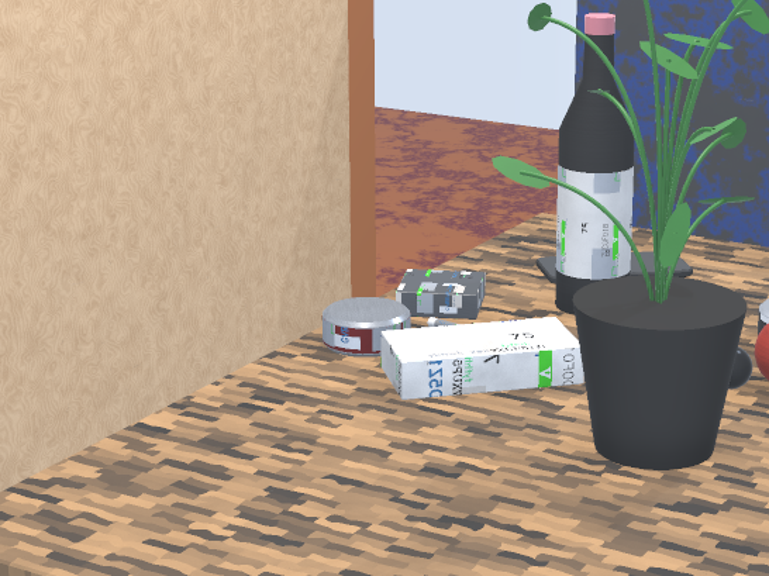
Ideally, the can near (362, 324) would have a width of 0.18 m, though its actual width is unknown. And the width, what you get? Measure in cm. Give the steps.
Depth ≈ 174.2 cm
Endpoints: (323, 327), (409, 327)
Size in pixels = 409 − 323 = 86 px
Focal length ≈ 1830 px
Physical size = depth × size in pixels / focal length = 174.2 × 86 / 1830 = 8.2 cm
